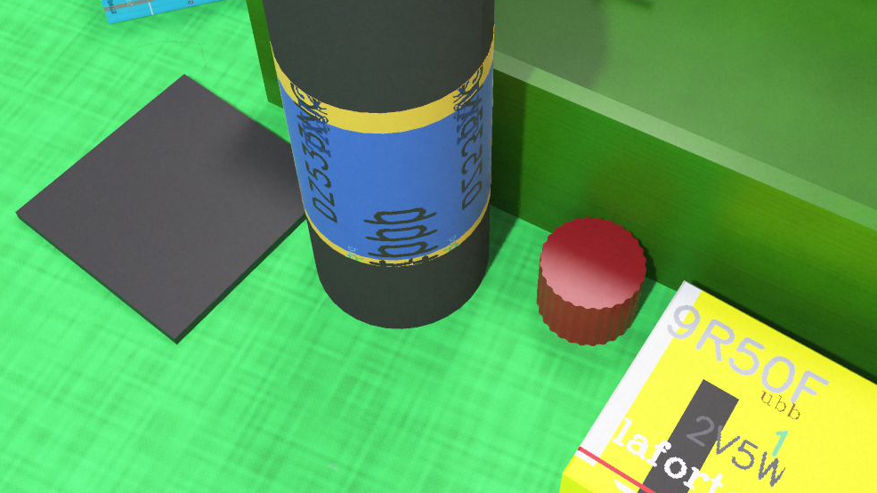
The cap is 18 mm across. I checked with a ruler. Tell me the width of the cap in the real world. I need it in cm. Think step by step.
Physical size = 1.8 cm (your figure)
Answer: 1.8 cm
